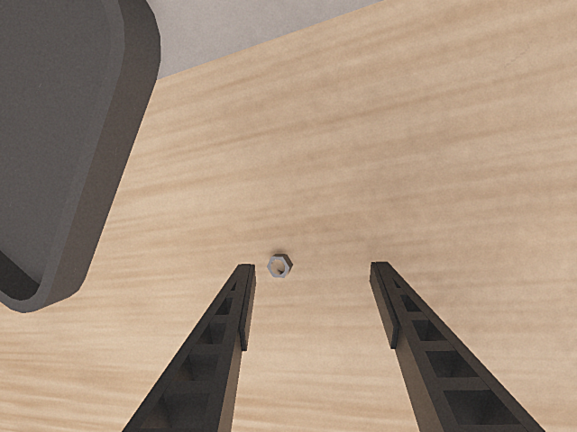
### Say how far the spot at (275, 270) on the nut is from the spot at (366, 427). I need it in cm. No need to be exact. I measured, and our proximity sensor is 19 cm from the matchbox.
8 cm

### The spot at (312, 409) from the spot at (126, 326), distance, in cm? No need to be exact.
11 cm

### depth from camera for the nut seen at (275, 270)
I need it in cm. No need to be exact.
17 cm

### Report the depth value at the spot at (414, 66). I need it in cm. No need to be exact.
13 cm

